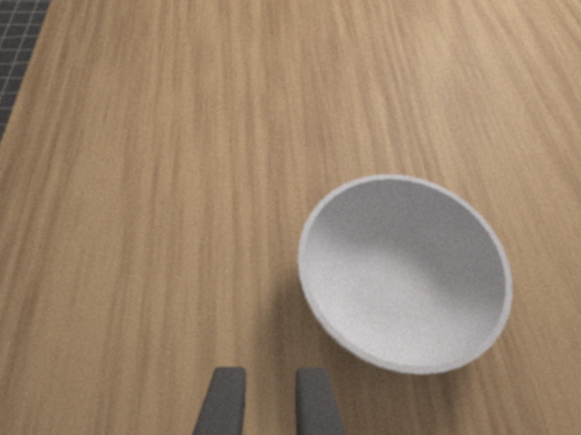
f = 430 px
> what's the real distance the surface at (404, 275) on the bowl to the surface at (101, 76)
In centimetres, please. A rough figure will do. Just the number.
24
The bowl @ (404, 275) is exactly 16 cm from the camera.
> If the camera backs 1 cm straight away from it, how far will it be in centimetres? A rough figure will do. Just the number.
17
